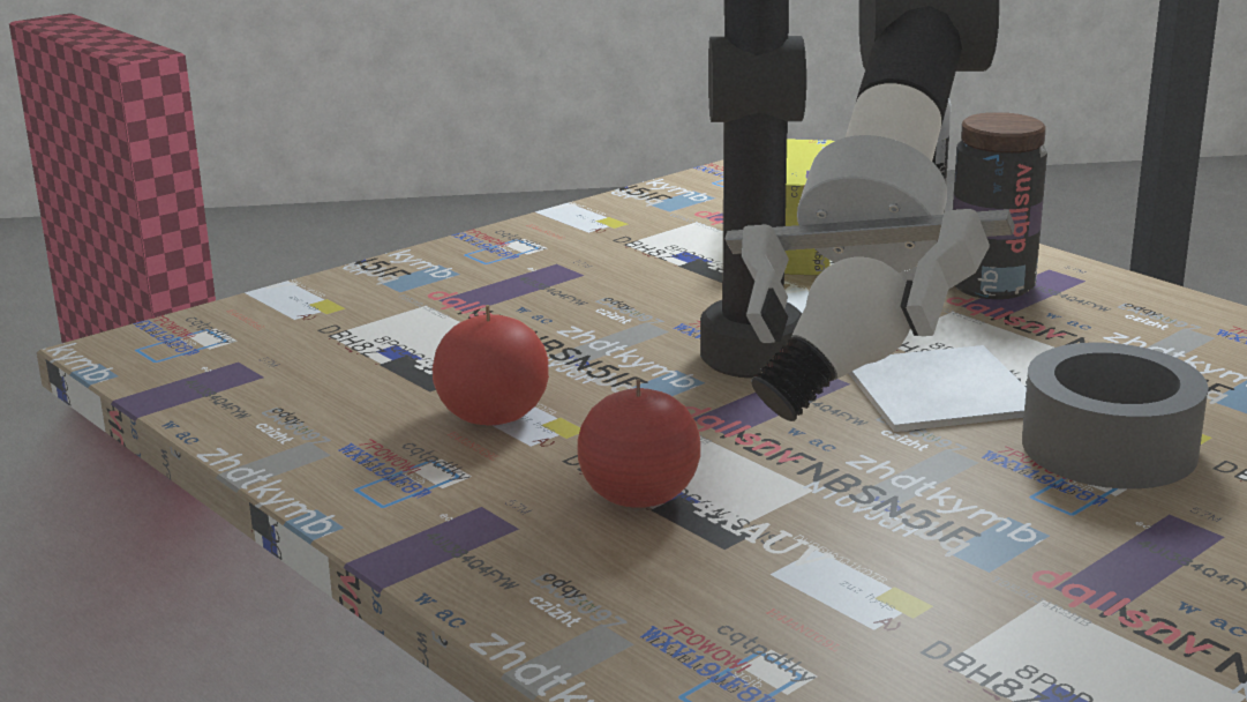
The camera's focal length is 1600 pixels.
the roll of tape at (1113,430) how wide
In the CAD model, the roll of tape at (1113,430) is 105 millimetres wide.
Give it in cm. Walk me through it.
Physical size ≈ 10.5 cm (your figure)
No estimate is needed, so the answer is 10.5 cm.
